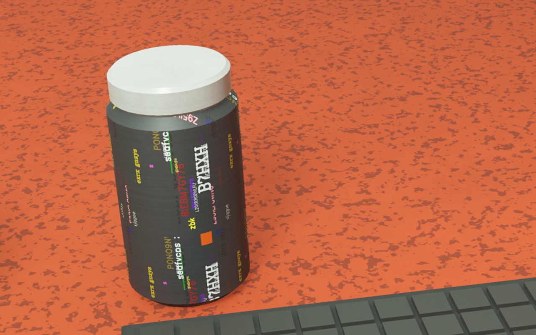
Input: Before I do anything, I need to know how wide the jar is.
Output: 2.5 inches
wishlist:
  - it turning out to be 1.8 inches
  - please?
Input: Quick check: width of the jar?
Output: 2.5 inches
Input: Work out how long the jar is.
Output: 5.3 inches
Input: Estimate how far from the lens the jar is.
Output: 19.7 inches
